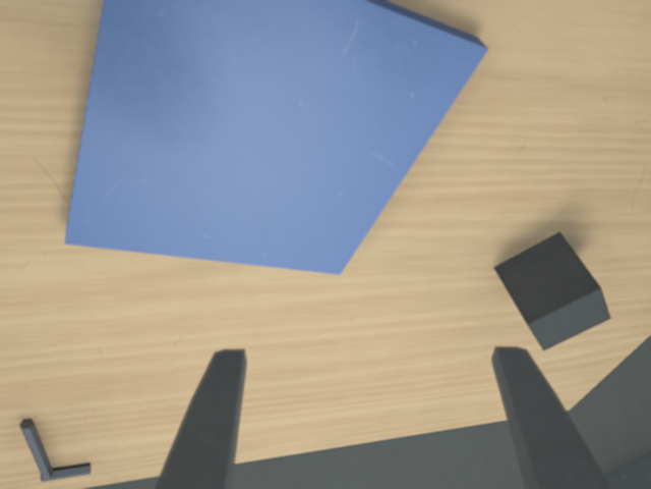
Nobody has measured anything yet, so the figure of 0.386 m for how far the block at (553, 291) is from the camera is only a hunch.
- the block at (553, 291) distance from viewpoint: 0.239 m
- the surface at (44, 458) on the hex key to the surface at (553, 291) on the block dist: 0.271 m
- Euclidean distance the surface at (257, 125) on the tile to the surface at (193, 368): 0.147 m
